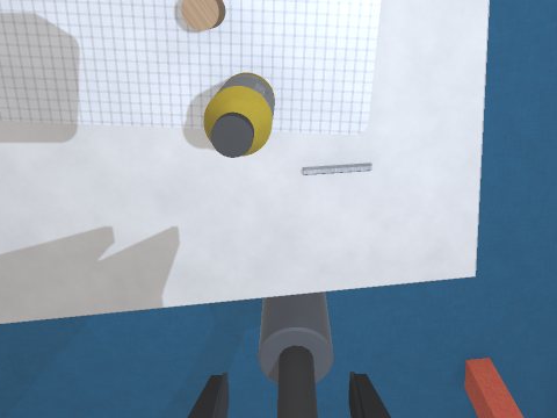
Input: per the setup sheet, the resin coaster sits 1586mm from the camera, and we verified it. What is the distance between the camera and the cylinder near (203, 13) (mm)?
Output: Relative to the camera, the cylinder near (203, 13) sits at a depth of 392mm.
